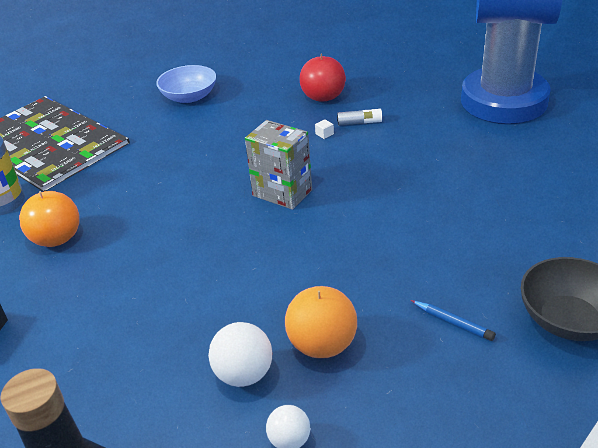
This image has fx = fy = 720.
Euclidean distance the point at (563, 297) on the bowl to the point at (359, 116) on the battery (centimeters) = 45.5
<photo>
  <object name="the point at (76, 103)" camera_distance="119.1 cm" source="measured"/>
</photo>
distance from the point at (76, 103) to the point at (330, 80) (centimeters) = 42.8
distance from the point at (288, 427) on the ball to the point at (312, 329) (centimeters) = 10.2
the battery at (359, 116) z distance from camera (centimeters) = 106.9
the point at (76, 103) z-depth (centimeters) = 119.1
